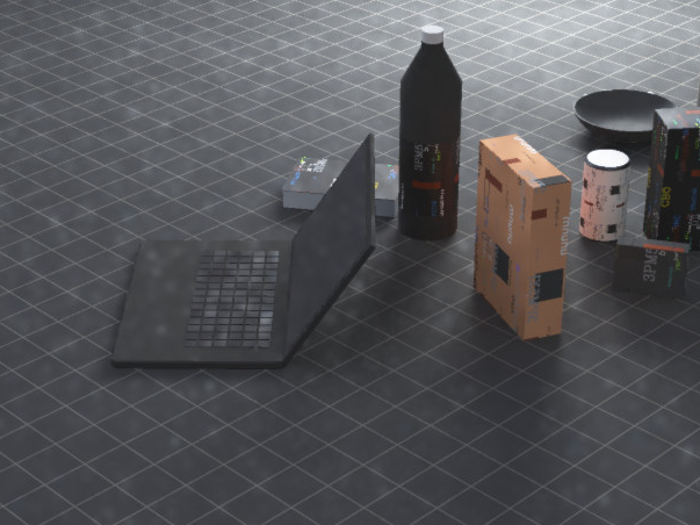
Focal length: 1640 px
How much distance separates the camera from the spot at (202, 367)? 210cm
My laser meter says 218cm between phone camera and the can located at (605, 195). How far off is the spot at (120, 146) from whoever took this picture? 249cm
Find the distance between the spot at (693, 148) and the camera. 212cm
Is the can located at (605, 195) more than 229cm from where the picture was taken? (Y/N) N
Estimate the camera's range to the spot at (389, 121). 257cm
